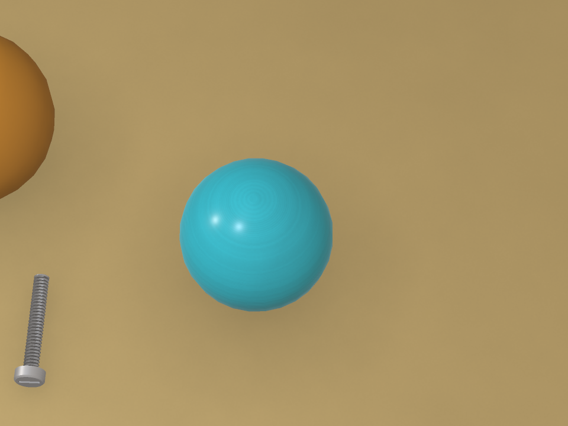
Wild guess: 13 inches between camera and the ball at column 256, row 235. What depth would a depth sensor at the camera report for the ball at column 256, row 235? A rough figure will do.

24 inches, roughly.

